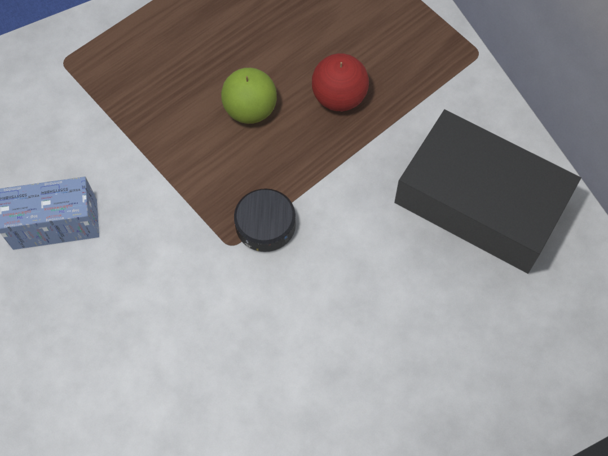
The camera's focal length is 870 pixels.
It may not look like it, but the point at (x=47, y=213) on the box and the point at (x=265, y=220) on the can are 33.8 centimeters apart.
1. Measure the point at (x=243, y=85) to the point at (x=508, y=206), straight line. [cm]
about 47.4 centimeters
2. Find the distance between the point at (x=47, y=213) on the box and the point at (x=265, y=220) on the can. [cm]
33.8 centimeters
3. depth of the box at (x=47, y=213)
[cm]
about 135.4 centimeters
